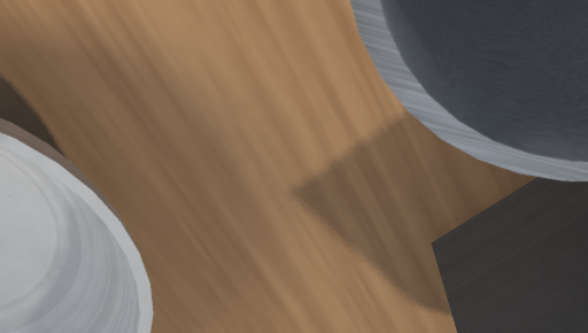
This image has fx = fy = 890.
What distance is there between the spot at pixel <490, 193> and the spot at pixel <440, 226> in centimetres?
A straight line from the spot at pixel <490, 193> to the spot at pixel <440, 226> would be 1.6 cm long.
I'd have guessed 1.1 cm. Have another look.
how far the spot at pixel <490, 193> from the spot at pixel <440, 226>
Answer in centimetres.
The spot at pixel <490, 193> and the spot at pixel <440, 226> are 1.6 cm apart.
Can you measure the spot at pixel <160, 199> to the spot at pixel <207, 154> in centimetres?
A string stretched from the spot at pixel <160, 199> to the spot at pixel <207, 154> would measure 1.8 cm.
